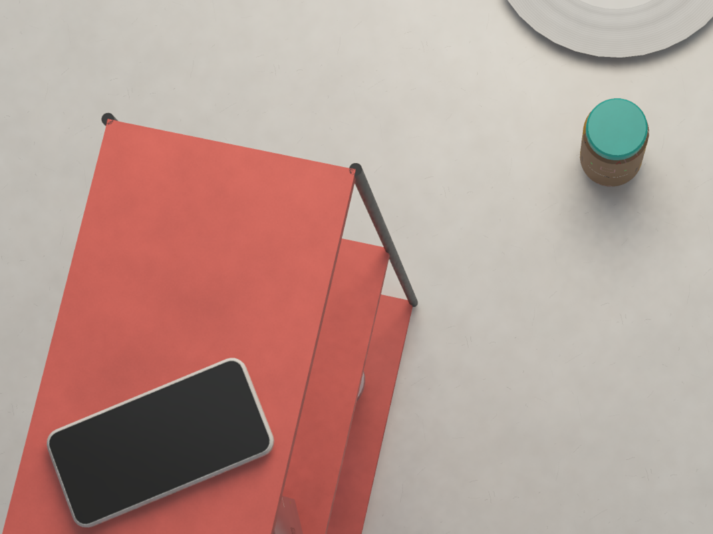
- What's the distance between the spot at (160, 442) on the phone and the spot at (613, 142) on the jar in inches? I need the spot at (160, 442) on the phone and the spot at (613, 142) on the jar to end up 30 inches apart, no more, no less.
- 26.6 inches
